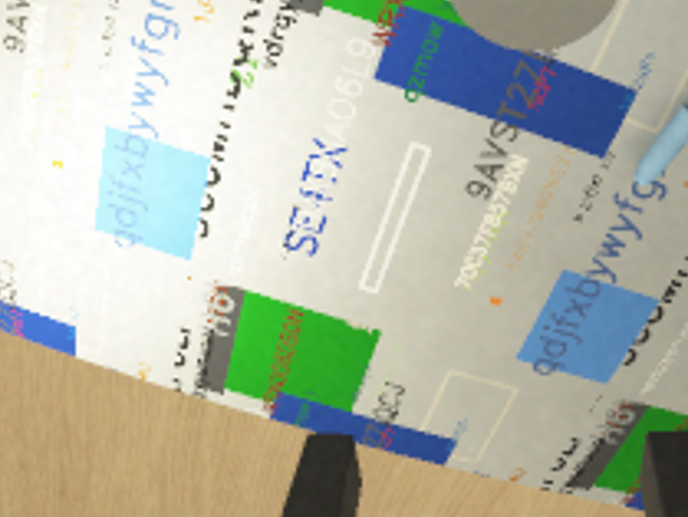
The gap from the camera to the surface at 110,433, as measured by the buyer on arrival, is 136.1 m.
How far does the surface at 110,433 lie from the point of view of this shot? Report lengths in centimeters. I think there's been a mix-up: it looks like 136.1cm, not 136.1 m.
